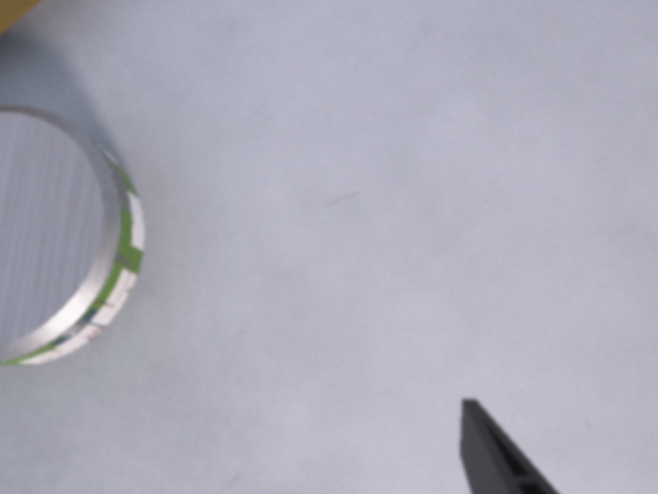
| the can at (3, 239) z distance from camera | 231 mm |
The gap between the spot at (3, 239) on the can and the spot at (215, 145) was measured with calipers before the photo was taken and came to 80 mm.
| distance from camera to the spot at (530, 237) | 256 mm |
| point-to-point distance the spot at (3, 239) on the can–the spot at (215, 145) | 80 mm |
